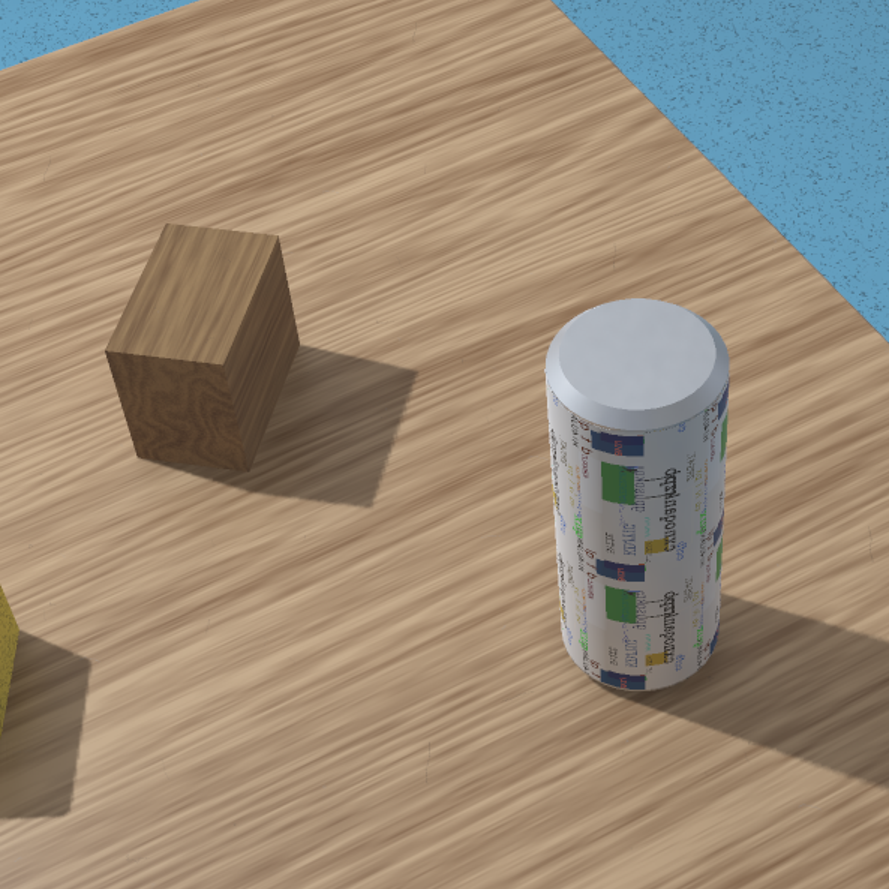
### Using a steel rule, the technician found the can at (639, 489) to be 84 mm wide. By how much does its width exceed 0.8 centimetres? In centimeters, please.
7.6

